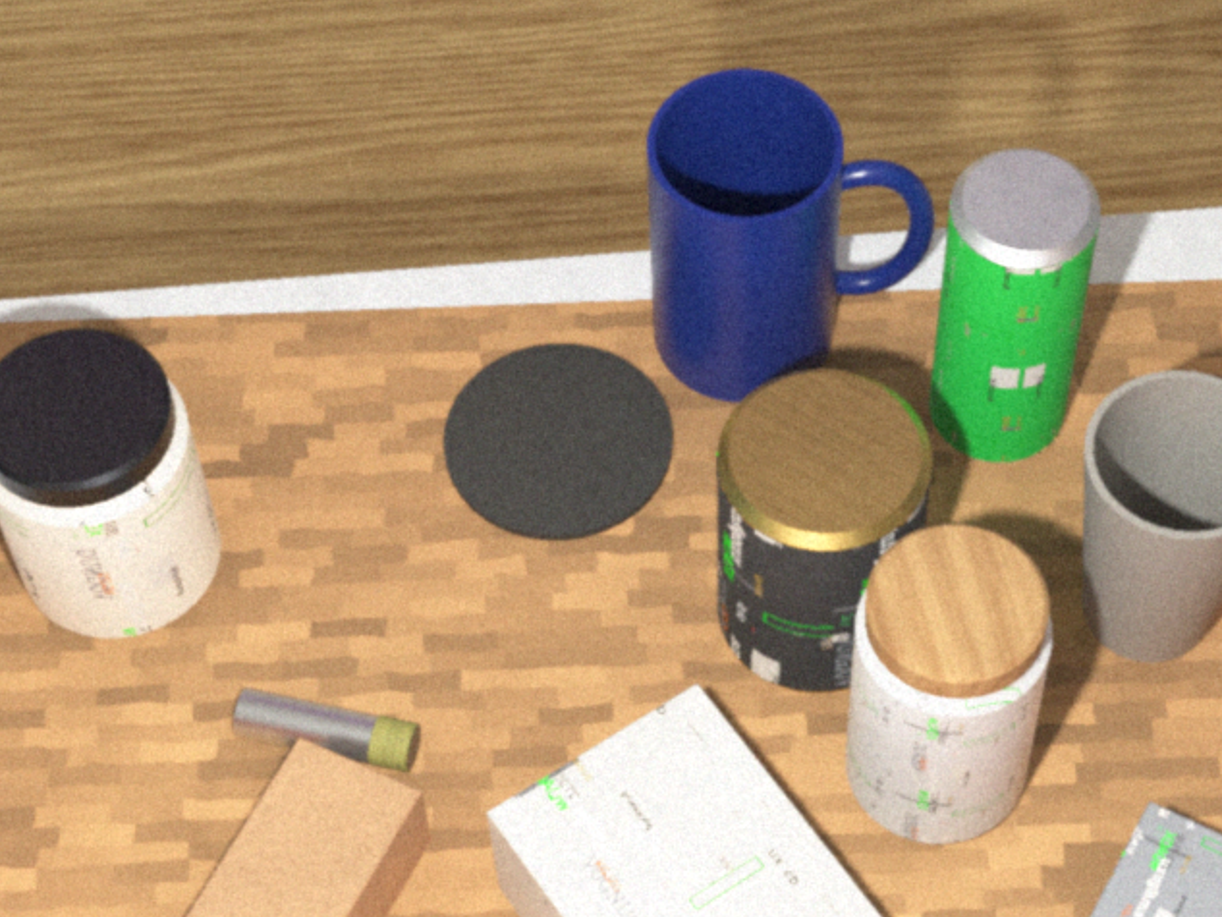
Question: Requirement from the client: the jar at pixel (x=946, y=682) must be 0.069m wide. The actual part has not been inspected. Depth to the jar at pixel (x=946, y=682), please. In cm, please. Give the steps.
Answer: Real span ~ 6.3 cm
Edges: (853, 666), (1039, 701)
Apparent span = sqrt((1039 - 853)**2 + (701 - 666)**2) = 189 px
Focal length ~ 2920 px
Distance = focal length * real span / apparent span = 2920 * 6.3 / 189 = 97.3 cm
